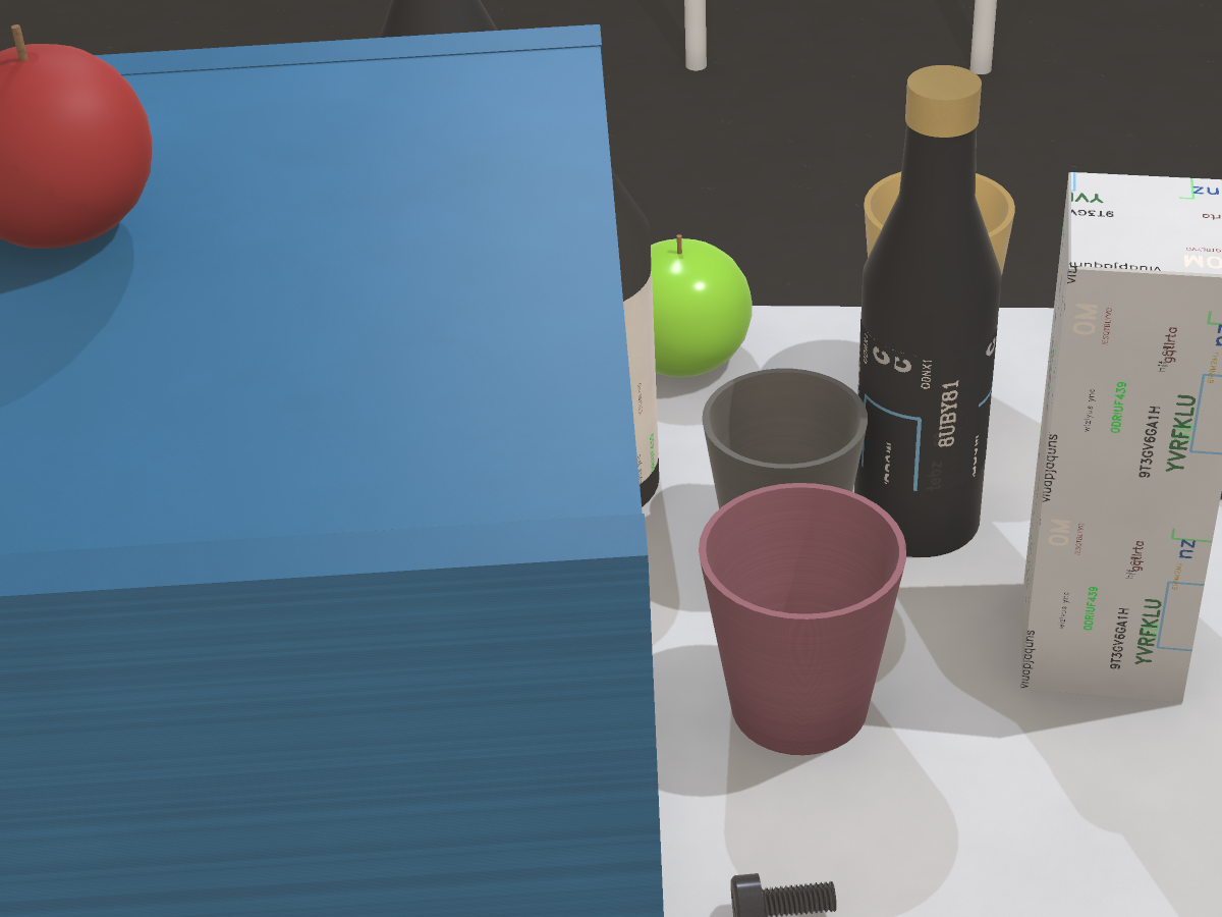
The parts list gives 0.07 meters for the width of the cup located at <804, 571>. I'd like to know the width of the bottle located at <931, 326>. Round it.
Roughly 0.05 meters
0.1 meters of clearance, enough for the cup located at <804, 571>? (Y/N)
Y
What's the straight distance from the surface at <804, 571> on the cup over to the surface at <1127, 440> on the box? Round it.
Roughly 0.14 meters
